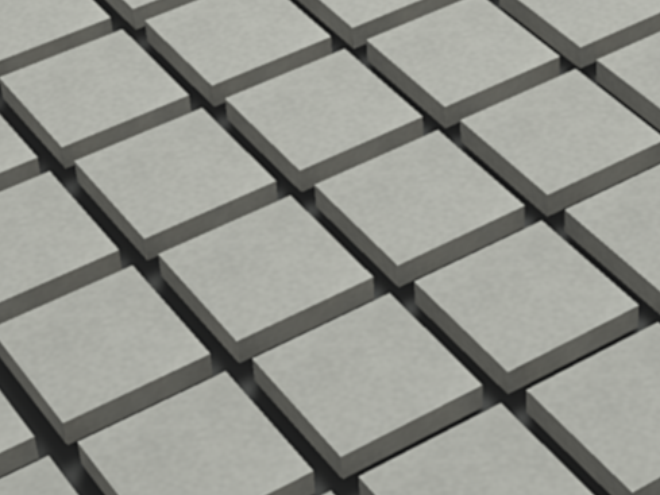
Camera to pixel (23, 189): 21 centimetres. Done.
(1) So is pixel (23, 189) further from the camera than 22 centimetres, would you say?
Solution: No.
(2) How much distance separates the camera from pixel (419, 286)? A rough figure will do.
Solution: Roughly 20 centimetres.
